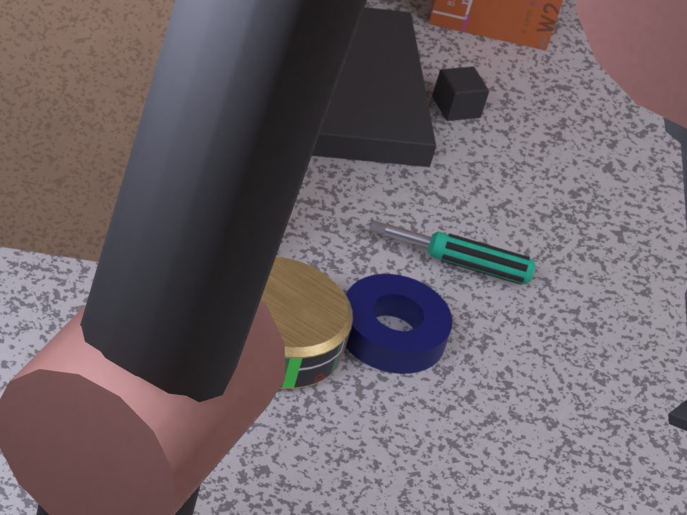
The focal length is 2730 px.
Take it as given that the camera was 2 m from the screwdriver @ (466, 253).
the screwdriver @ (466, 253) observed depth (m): 2
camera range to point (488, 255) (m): 2
